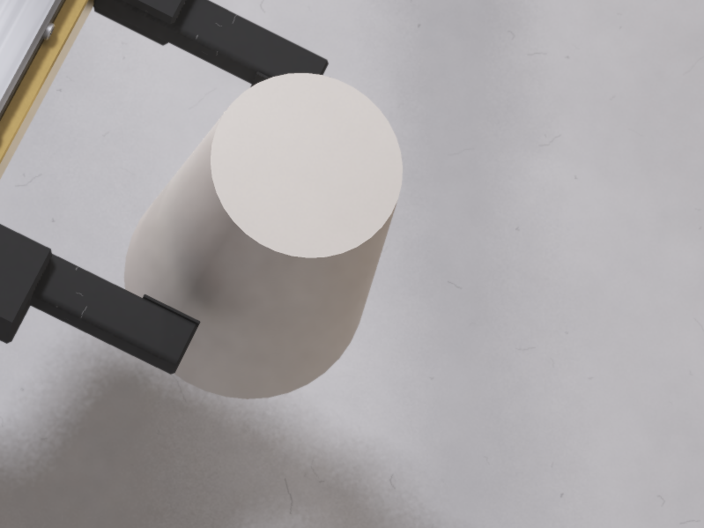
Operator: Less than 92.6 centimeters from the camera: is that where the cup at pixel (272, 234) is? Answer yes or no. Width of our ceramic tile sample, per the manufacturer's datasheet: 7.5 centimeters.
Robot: Yes
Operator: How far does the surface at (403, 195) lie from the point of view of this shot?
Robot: Approximately 108 centimeters
